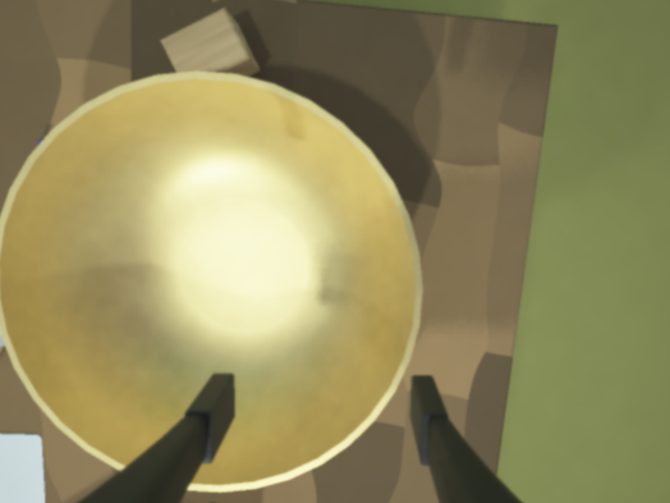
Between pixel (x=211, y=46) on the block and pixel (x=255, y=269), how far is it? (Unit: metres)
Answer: 0.12 m
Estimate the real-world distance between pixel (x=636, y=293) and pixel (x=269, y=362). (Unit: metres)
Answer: 0.93 m
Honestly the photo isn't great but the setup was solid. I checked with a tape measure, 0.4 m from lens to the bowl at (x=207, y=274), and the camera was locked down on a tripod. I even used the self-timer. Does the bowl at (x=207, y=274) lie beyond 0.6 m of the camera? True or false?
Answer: False
